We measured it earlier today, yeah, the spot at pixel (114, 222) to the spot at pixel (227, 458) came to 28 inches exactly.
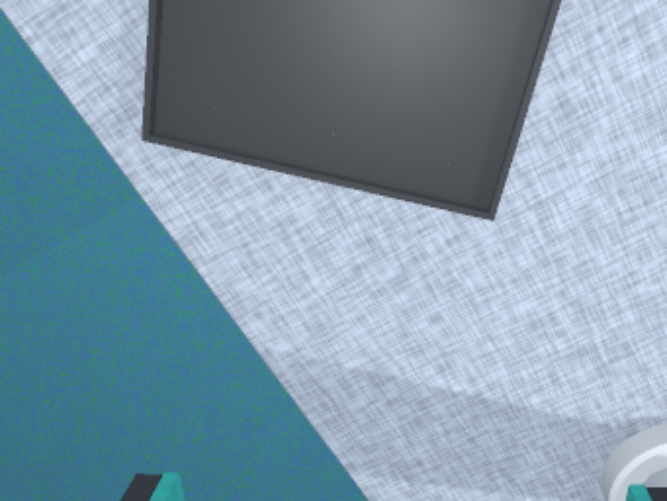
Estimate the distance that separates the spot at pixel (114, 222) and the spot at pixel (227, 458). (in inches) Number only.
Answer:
28
